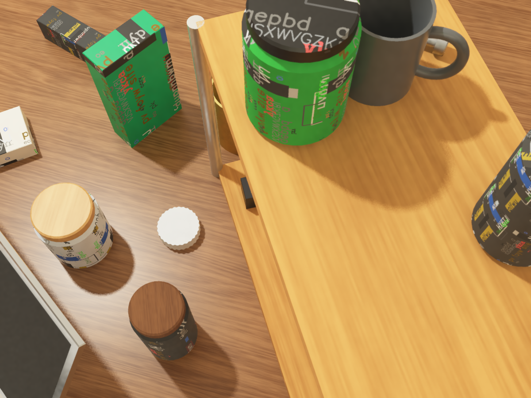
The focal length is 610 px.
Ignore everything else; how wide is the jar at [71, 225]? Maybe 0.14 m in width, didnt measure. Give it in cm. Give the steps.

Depth ~ 72.7 cm
Endpoints: (47, 247), (97, 203)
Apparent size = sqrt((97 - 47)**2 + (247 - 203)**2) = 67 px
Actual size = depth * apparent size / focal length = 72.7 * 67 / 610 = 8.0 cm
